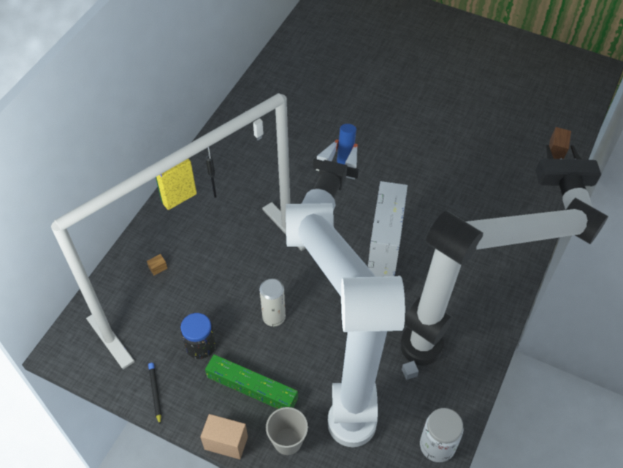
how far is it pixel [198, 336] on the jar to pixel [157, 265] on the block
about 26 centimeters
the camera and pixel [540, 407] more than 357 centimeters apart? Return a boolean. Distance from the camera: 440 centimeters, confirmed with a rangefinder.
true
